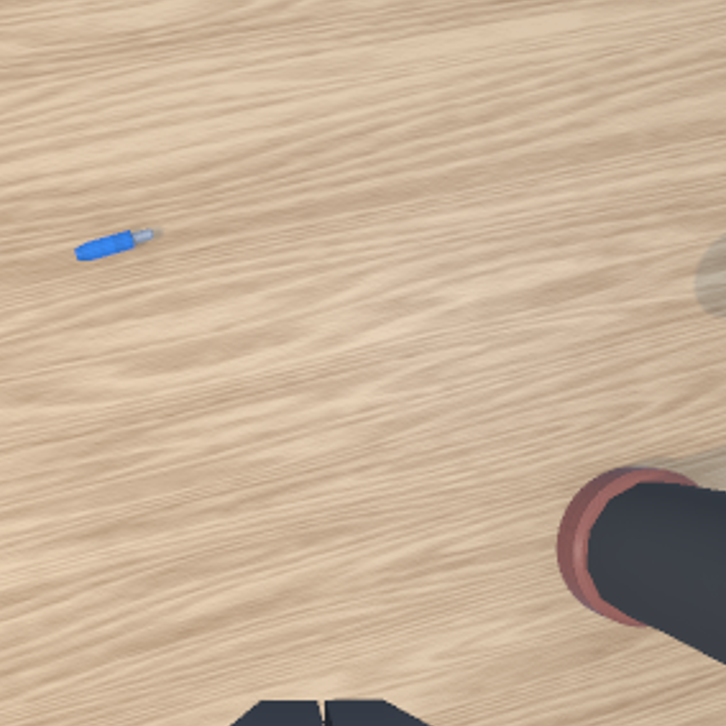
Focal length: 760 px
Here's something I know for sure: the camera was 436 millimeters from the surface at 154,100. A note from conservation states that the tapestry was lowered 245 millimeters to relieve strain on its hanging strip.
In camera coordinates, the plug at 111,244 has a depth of 415 millimeters.
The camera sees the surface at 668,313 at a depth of 526 millimeters.
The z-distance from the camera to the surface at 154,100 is 436 millimeters.
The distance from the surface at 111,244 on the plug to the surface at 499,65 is 254 millimeters.
